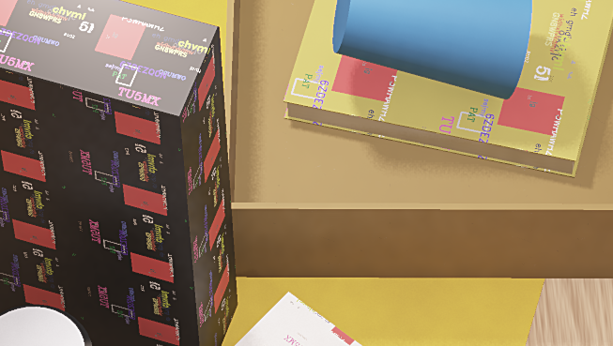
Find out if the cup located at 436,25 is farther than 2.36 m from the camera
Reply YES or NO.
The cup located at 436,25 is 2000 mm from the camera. NO
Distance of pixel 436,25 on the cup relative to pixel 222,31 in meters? 0.17
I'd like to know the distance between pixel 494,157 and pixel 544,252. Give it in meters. 0.09
